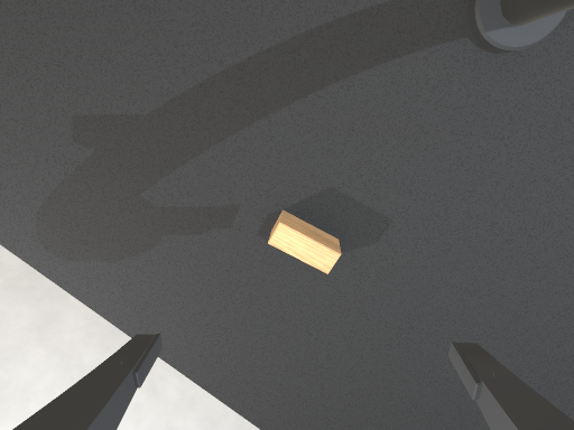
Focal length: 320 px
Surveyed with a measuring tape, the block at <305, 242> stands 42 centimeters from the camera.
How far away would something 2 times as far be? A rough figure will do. 84 centimeters.
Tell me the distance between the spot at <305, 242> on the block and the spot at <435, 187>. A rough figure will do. Approximately 19 centimeters.
